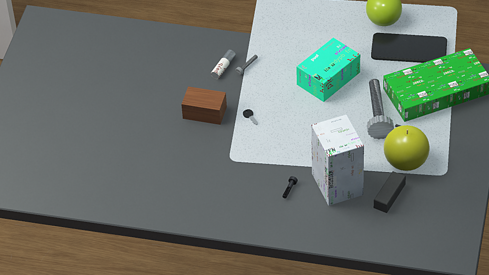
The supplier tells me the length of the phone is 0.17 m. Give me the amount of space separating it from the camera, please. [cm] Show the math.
Actual span ≈ 17.0 cm, as given
Endpoints: (372, 45), (446, 50)
Span in pixels = √((446 − 372)² + (50 − 45)²) = 74 px
Focal length ≈ 1740 px
Distance = focal length × actual span ÷ span in pixels = 1740 × 17.0 ÷ 74 = 399.7 cm
